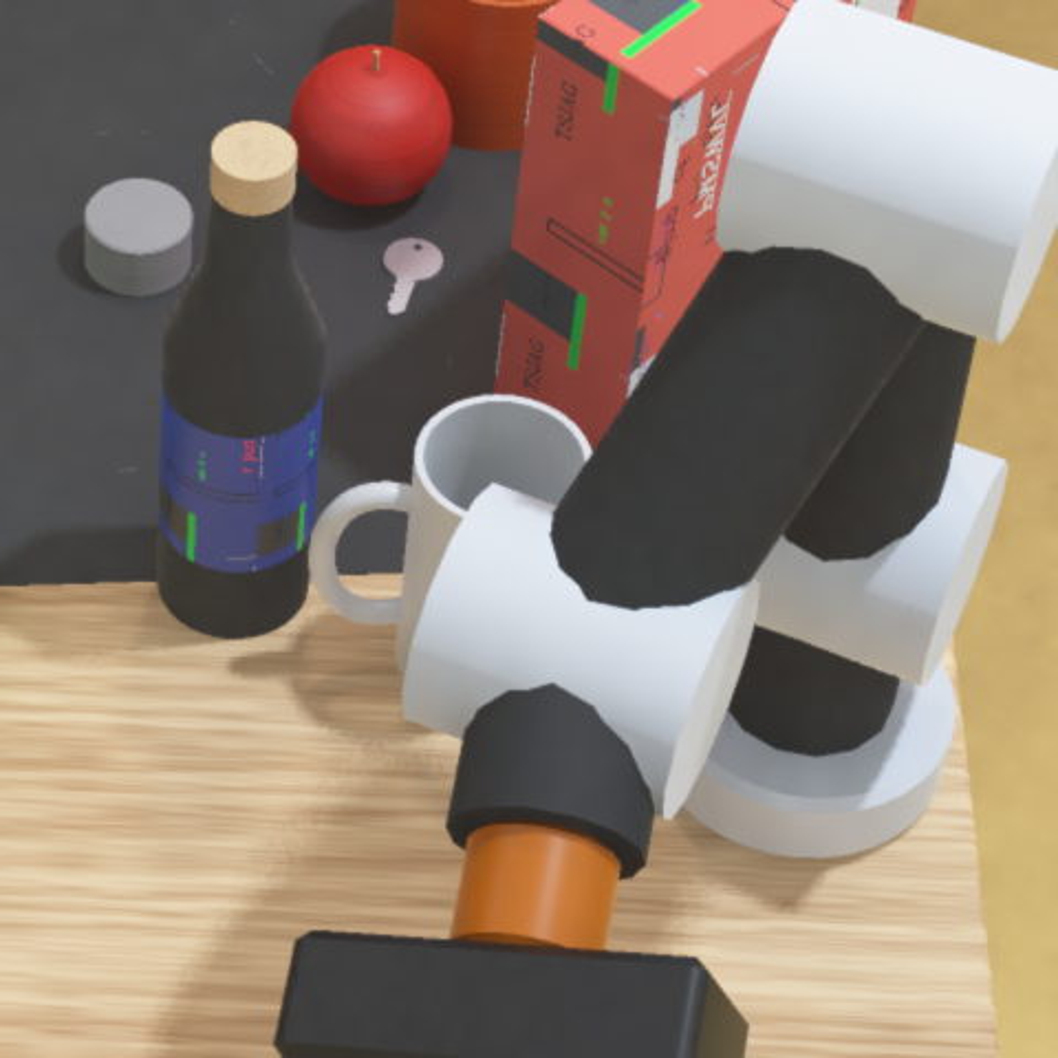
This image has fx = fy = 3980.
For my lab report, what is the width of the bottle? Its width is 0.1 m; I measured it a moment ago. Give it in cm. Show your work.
Real span = 10.0 cm (your figure)
No estimate is needed, so the answer is 10.0 cm.
